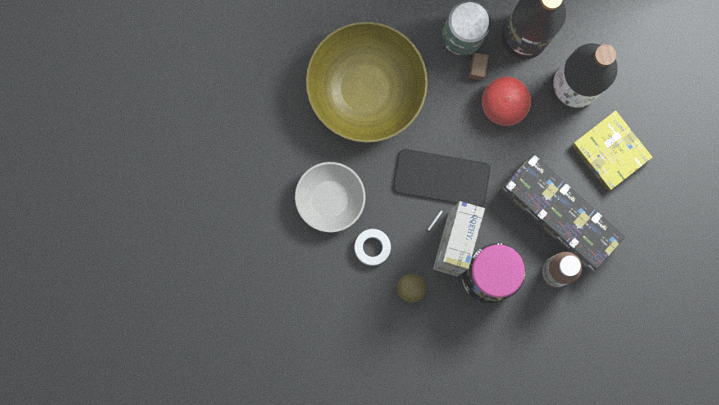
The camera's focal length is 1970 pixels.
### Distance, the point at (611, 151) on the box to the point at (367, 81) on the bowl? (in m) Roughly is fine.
about 0.4 meters

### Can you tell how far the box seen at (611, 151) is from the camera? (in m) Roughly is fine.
about 3.1 meters

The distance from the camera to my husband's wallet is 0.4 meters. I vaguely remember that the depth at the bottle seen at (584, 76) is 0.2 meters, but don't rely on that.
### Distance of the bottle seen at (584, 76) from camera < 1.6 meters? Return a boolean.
false

